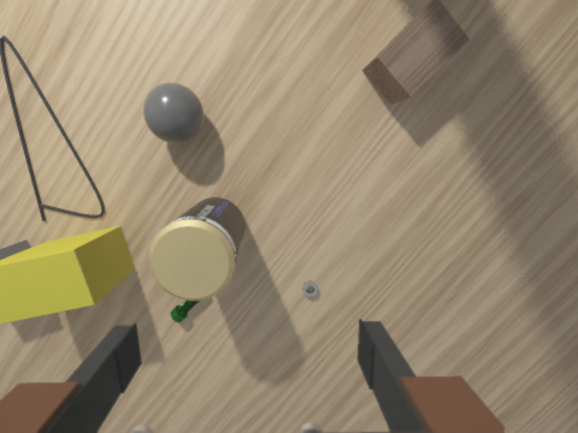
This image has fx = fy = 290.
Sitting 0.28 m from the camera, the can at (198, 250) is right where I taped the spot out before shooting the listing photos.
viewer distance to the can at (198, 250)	0.28 m
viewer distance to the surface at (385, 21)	0.4 m
